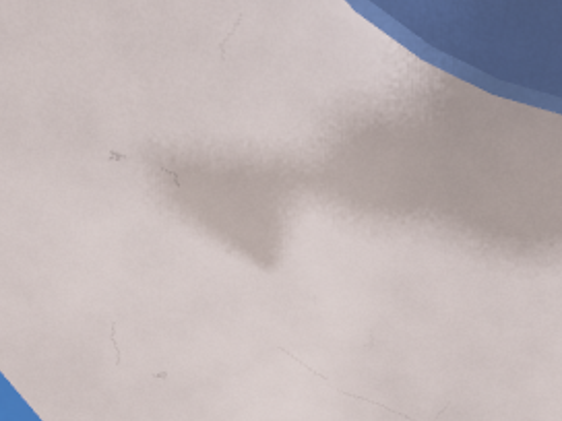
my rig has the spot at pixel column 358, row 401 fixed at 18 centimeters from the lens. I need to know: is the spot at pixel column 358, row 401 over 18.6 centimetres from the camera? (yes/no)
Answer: no
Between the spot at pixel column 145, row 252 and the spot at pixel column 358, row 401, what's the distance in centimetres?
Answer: approximately 7.1 centimetres
